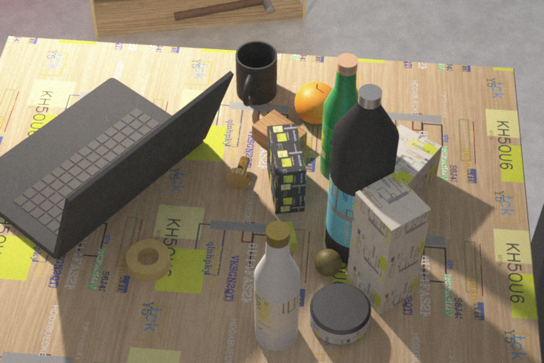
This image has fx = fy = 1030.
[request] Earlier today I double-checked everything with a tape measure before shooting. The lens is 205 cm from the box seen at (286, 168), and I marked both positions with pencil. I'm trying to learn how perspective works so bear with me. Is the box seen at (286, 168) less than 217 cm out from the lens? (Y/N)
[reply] Y
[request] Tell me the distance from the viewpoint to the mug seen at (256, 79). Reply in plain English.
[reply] The depth is 229 cm.
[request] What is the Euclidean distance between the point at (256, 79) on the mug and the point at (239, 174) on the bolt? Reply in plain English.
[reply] Straight line: 26 cm.
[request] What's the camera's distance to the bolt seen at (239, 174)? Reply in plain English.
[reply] Depth: 215 cm.
